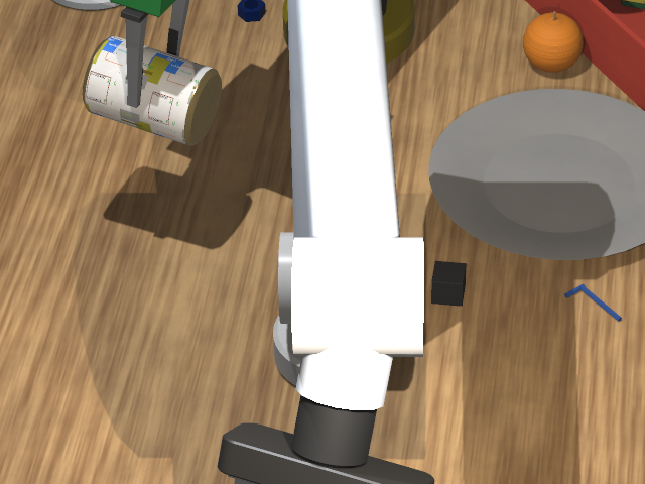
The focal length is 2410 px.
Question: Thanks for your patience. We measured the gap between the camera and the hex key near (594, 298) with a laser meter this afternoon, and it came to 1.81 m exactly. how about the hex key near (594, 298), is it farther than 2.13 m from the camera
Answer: no

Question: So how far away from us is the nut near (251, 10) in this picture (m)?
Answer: The nut near (251, 10) sits 2.07 m from the camera.

